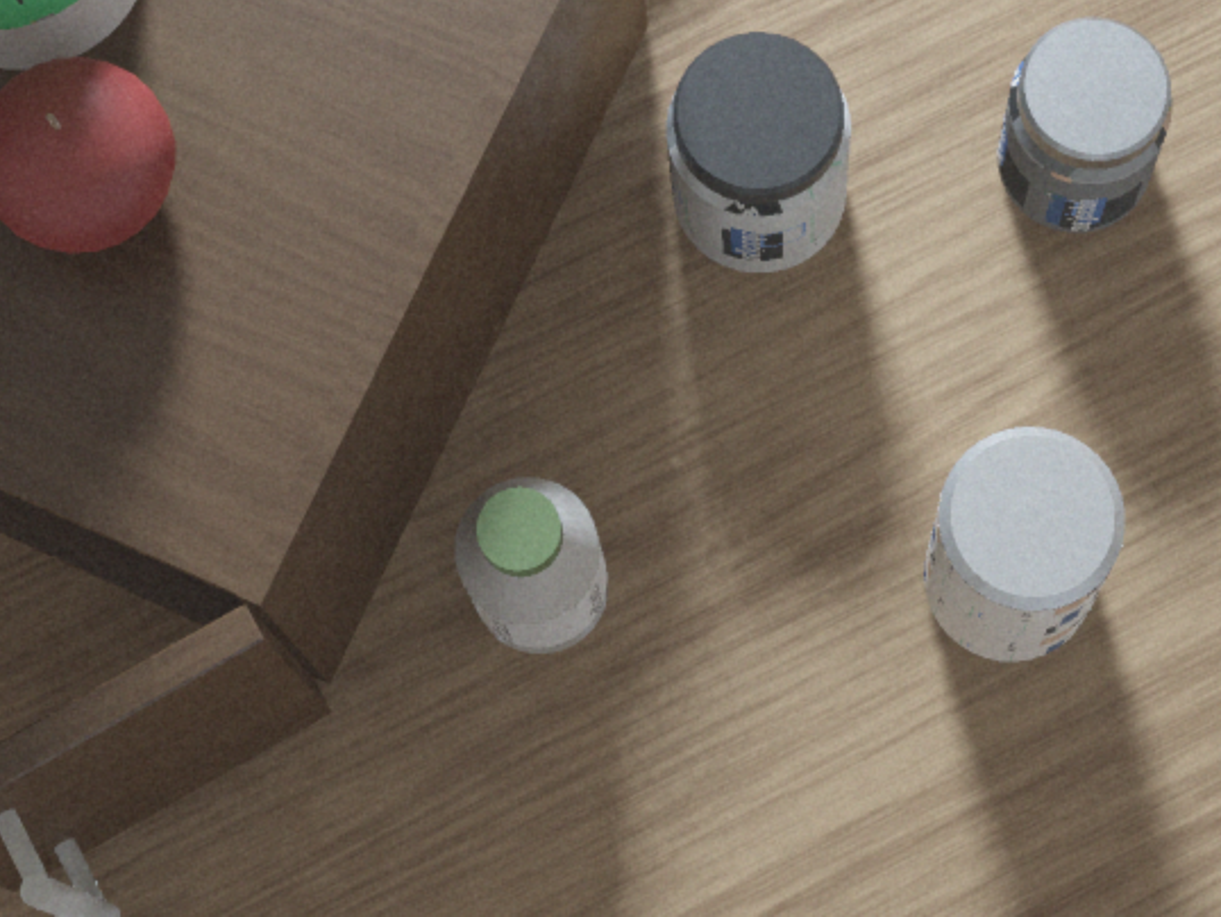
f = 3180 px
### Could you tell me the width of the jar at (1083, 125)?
Somewhere near 6 centimetres.

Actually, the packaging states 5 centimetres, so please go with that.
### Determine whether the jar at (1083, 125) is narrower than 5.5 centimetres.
Yes.

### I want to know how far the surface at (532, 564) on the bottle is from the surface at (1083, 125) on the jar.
I get 22 centimetres.

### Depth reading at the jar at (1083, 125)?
Depth: 99.4 centimetres.

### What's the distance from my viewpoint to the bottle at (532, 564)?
The depth is 93.7 centimetres.

